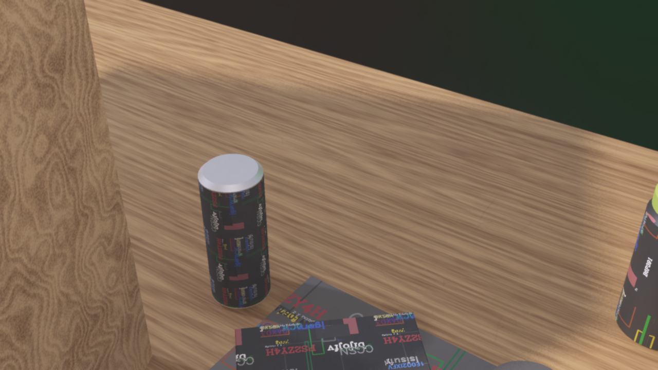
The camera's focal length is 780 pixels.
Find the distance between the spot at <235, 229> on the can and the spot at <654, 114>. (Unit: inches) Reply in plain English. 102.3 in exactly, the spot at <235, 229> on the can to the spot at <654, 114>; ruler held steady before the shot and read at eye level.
Straight line: 102.3 in.
